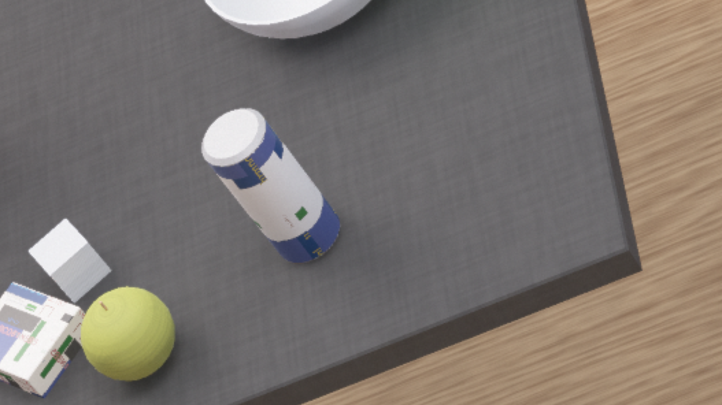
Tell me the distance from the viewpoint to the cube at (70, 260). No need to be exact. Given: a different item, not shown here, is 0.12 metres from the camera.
The cube at (70, 260) sits about 2.7 metres away.
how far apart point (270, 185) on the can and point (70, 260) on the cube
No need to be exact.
Straight line: 0.2 metres.
